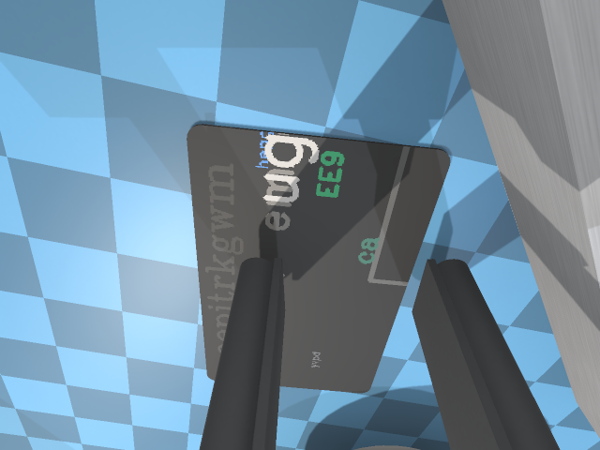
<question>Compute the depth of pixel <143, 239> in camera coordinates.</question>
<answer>approximately 8.6 cm</answer>
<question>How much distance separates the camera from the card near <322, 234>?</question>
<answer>approximately 8.2 cm</answer>
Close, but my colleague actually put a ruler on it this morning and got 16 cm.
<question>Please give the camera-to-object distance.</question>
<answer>16 cm</answer>
